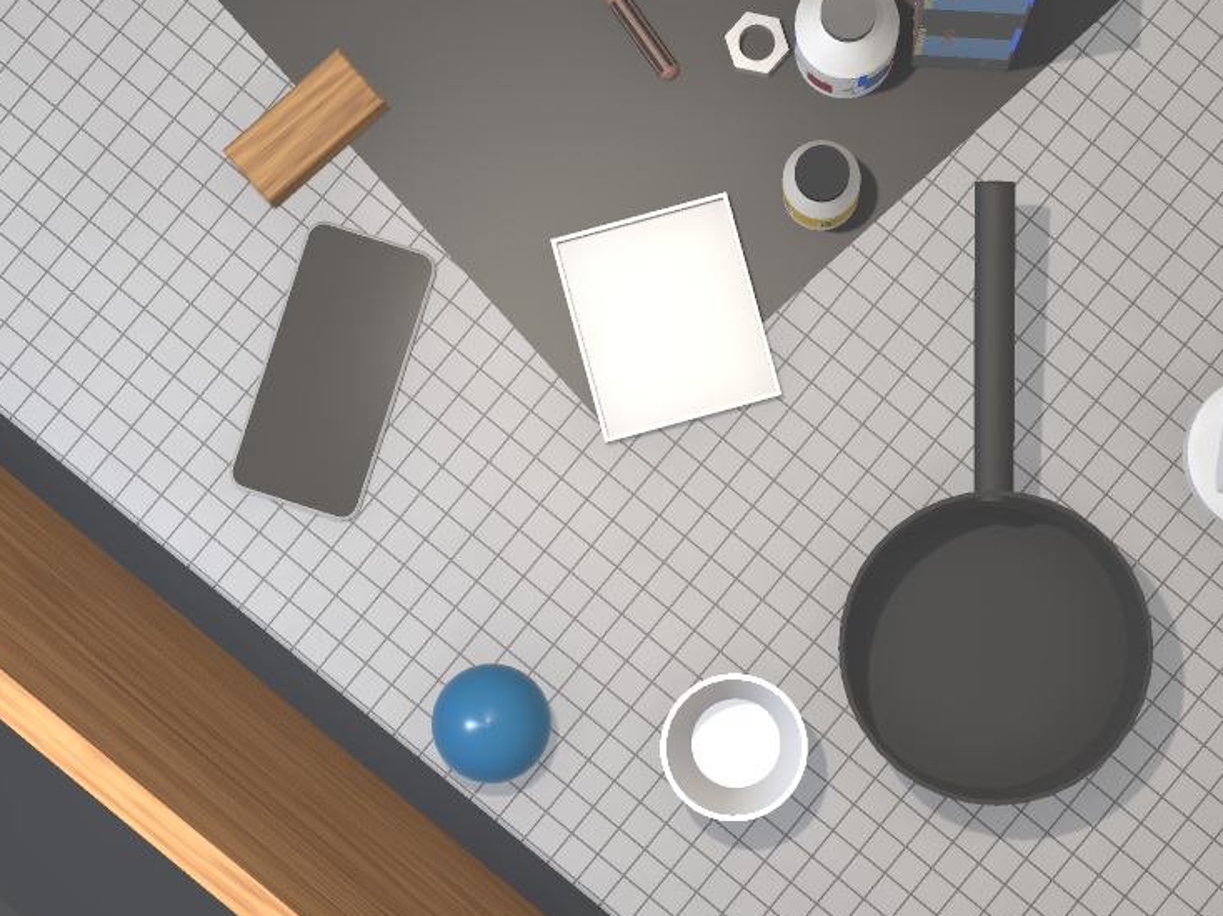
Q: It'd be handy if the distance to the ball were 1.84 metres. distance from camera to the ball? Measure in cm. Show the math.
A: Physical size: about 6.5 cm
Edges: (438, 750), (544, 697)
Apparent size = sqrt((544 - 438)^2 + (750 - 697)^2) = 119 px
Focal length: about 3780 px
Depth = focal length * physical size / apparent size = 3780 * 6.5 / 119 = 206.5 cm
